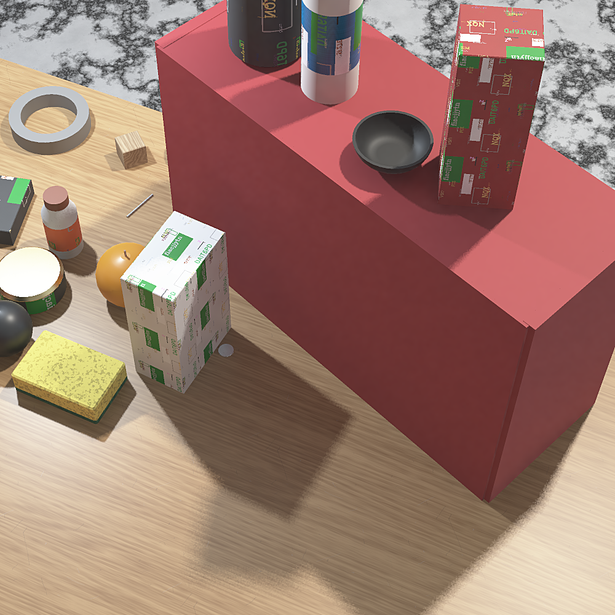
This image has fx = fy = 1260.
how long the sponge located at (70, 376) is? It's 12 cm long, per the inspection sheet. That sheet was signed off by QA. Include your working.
Real size = 12.0 cm (your figure)
Answer: 12.0 cm
